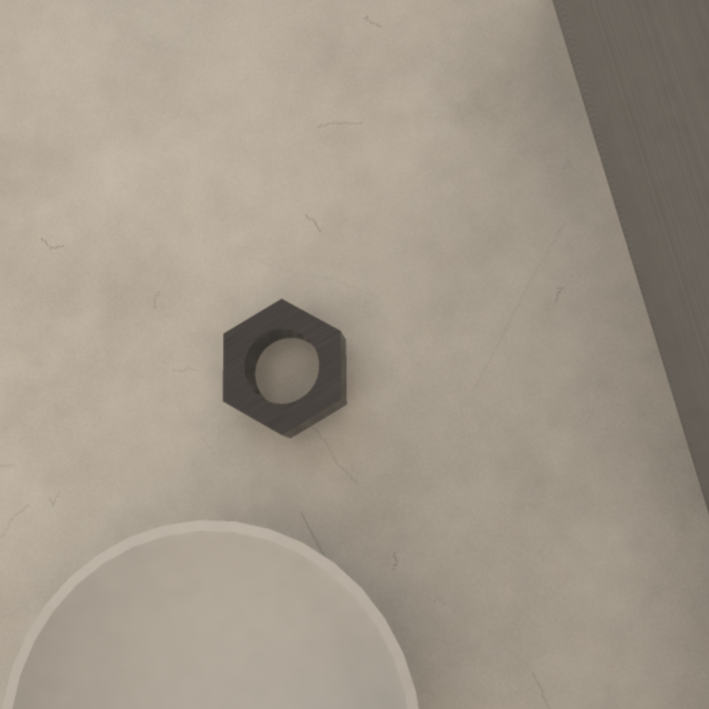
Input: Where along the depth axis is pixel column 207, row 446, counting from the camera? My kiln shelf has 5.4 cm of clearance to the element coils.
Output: 36.7 cm
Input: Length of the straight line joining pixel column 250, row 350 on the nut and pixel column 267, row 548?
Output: 6.5 cm
